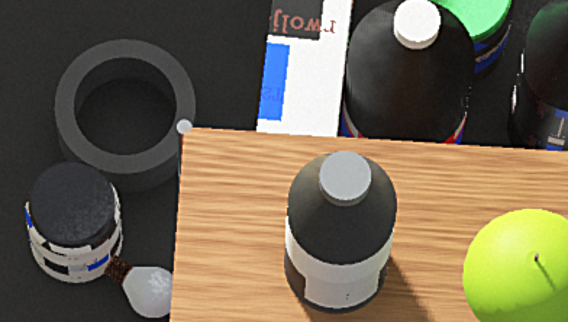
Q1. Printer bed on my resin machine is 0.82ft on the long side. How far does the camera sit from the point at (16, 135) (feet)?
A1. 9.1ft

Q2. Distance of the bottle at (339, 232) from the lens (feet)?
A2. 7.2ft

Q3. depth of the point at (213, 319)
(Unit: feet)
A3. 7.7ft

